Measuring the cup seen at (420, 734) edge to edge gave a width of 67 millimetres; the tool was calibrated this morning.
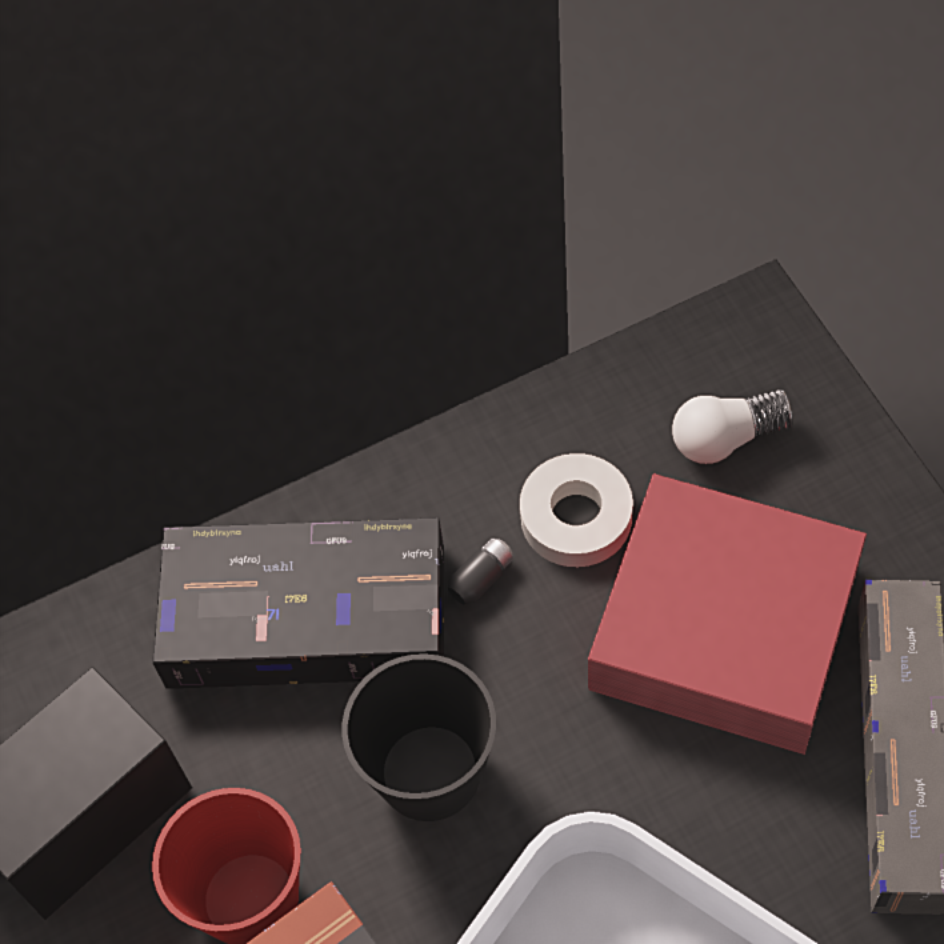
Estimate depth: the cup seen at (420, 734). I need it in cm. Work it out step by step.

Actual size ≈ 6.7 cm (your figure)
Endpoints: (368, 675), (477, 785)
Apparent size = sqrt((477 - 368)^2 + (785 - 675)^2) = 155 px
Focal length ≈ 1880 px
Distance = focal length * actual size / apparent size = 1880 * 6.7 / 155 = 81.3 cm
